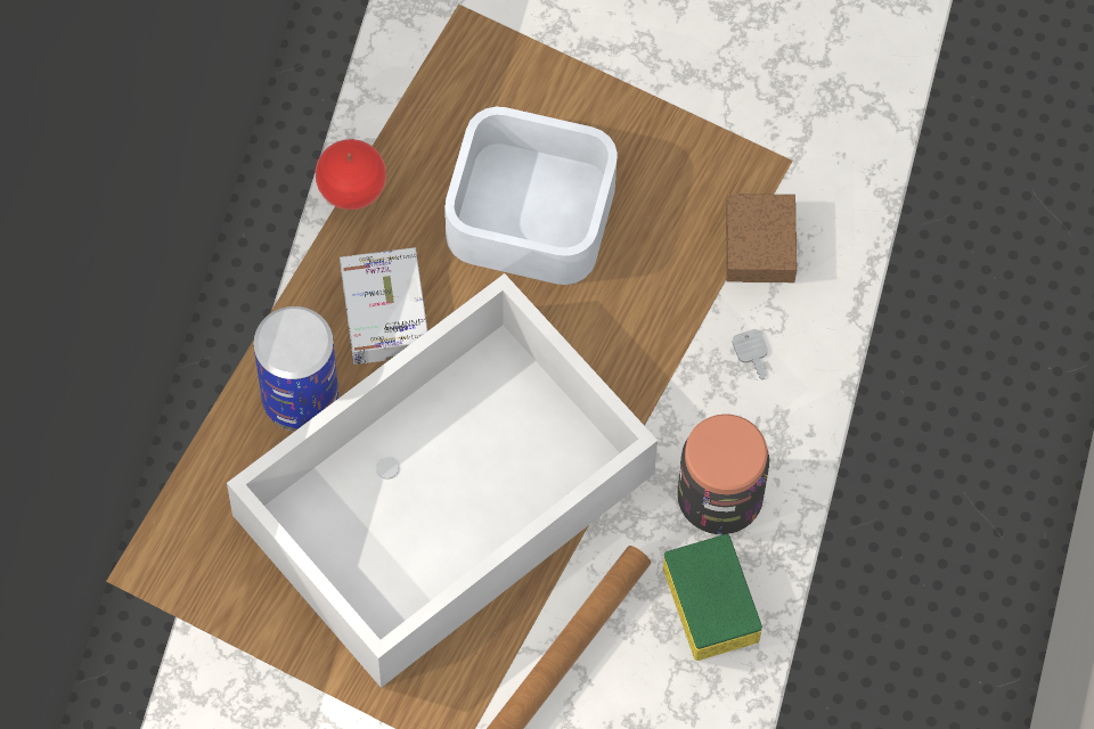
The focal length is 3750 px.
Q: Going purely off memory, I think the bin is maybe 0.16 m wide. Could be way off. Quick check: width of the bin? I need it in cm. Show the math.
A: Depth ~ 324.1 cm
Endpoints: (453, 177), (607, 213)
Span in pixels = sqrt((607 - 453)**2 + (213 - 177)**2) = 158 px
True span = depth * span in pixels / focal length = 324.1 * 158 / 3750 = 13.7 cm
